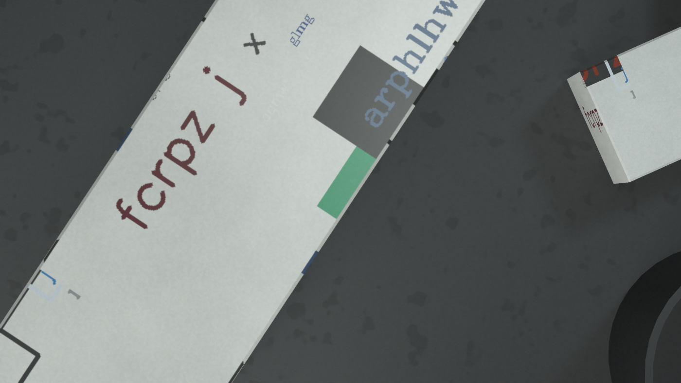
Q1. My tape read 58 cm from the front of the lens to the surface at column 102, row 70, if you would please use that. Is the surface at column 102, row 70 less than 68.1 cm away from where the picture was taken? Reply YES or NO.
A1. YES

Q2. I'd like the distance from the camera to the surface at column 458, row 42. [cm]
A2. 58 cm

